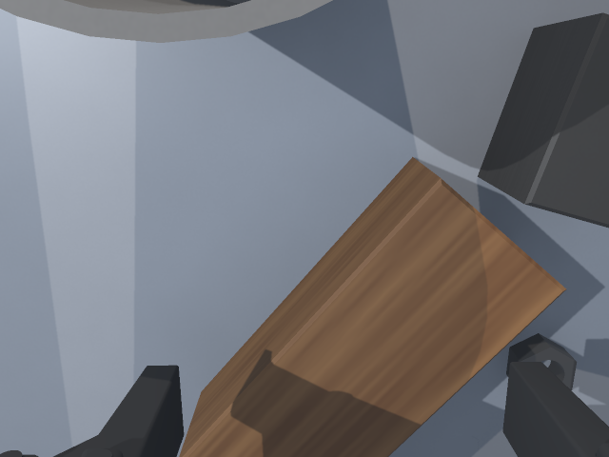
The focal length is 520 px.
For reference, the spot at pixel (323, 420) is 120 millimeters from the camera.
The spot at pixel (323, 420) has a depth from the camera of 120 millimeters.
